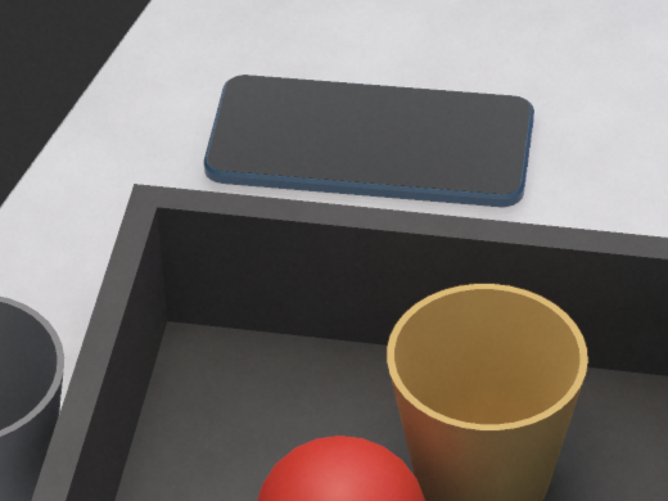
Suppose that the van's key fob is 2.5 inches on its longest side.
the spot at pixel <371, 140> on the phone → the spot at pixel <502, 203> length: 2.9 inches
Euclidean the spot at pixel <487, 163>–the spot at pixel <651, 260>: 6.3 inches
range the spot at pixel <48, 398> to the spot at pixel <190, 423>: 4.1 inches
